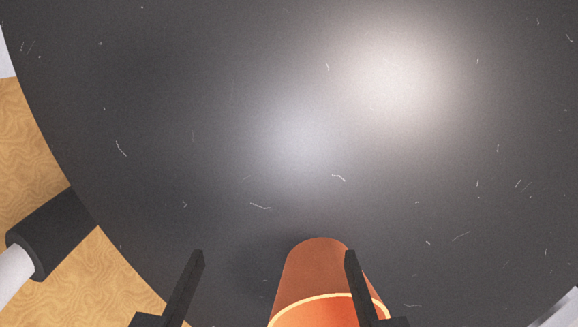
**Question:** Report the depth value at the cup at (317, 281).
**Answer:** 17.3 centimetres.

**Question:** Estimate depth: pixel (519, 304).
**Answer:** 30.3 centimetres.

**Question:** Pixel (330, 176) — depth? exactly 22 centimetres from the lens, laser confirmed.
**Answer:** 22 centimetres.

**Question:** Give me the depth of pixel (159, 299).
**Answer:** 63.8 centimetres.

